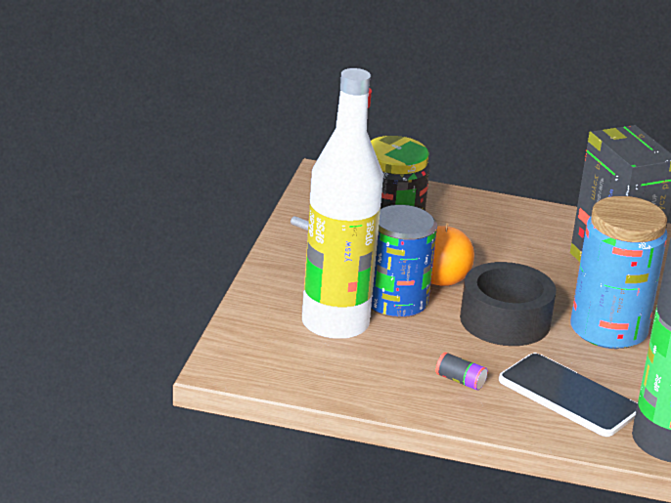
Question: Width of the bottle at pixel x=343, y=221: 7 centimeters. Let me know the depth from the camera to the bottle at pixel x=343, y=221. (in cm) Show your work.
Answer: Actual span = 7.0 cm (as stated)
Opposite edges: (310, 200), (380, 206)
Span in the image = √((380 − 310)² + (206 − 200)²) = 70 px
Focal length ≈ 1760 px
Depth = focal length × actual span ÷ span in the image = 1760 × 7.0 ÷ 70 = 176.0 cm
